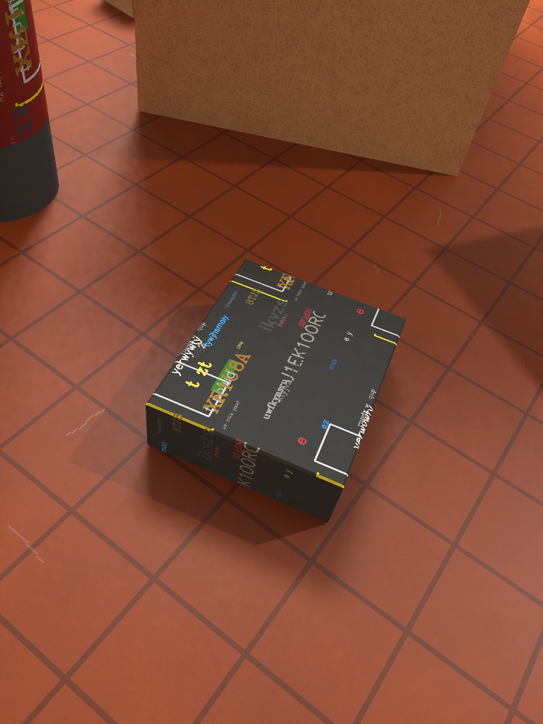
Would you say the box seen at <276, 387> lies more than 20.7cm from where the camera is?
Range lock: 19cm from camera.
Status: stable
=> no
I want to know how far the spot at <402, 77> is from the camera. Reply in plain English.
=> It's 28.7cm away.
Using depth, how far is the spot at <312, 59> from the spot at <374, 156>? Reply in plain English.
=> 5.8cm
